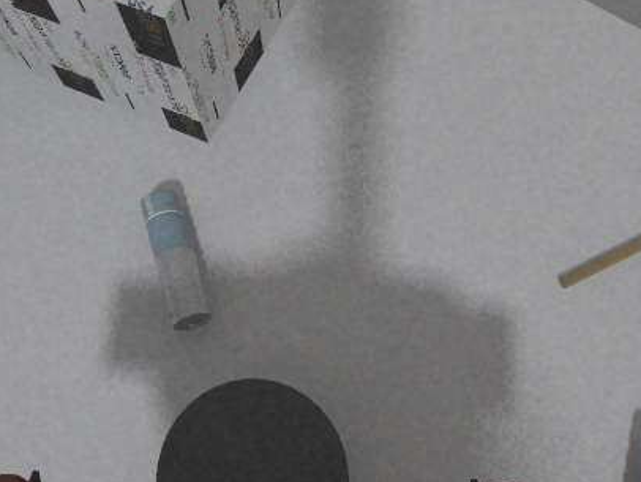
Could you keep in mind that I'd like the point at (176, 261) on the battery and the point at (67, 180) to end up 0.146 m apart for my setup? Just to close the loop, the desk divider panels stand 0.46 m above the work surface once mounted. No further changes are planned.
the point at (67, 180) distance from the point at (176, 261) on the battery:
0.067 m
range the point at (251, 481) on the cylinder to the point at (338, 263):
0.086 m
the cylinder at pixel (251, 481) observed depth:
0.161 m
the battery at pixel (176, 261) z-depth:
0.209 m
